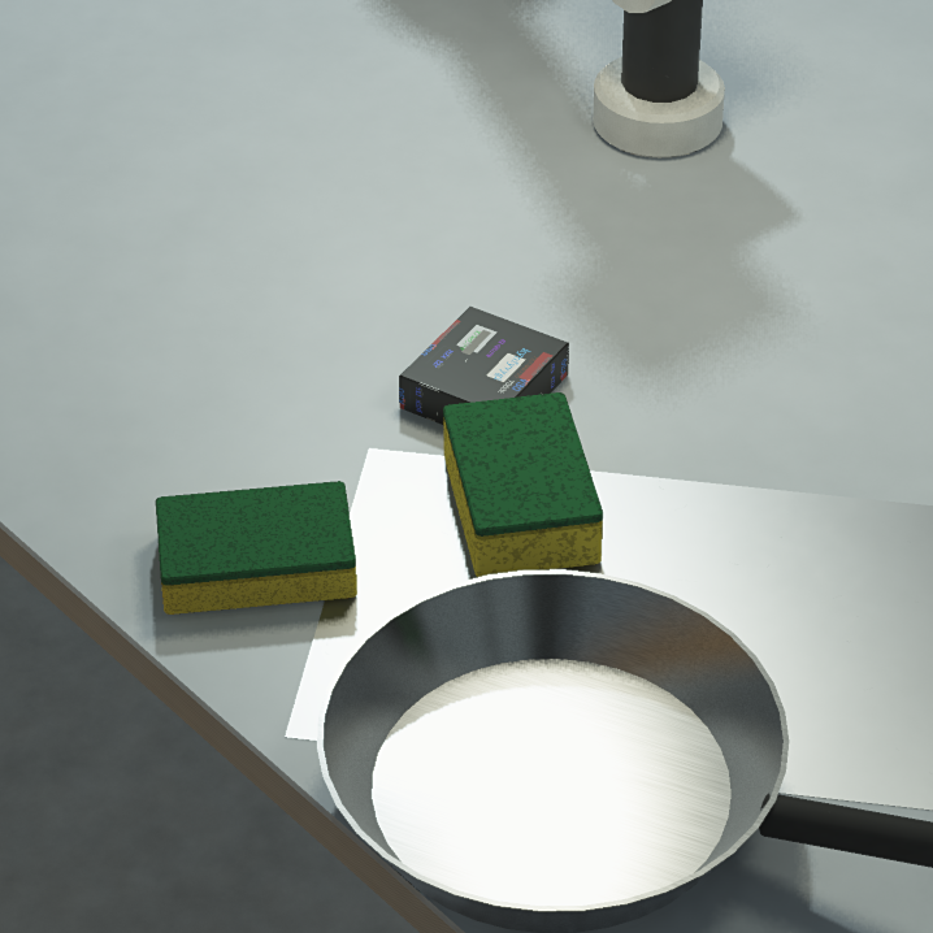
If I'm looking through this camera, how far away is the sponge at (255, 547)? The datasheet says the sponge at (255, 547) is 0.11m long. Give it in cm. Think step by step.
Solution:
Real span ≈ 11.0 cm, as given
Endpoints: (160, 556), (353, 538)
Span in the image = √((353 − 160)² + (556 − 538)²) = 194 px
Focal length ≈ 2750 px
Distance from the camera = focal length × real span / span in the image = 2750 × 11.0 / 194 = 155.9 cm
